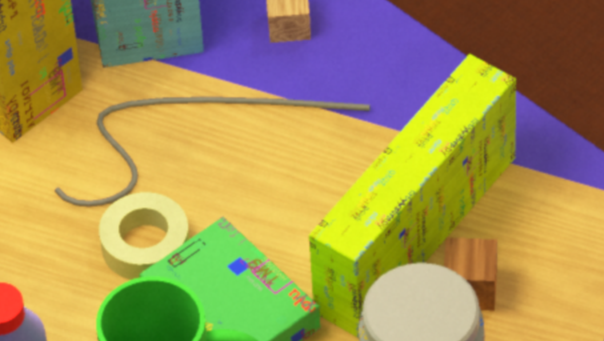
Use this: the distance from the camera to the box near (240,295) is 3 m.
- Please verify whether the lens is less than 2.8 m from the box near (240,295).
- No.
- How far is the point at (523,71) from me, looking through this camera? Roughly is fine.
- That's 4.2 m.
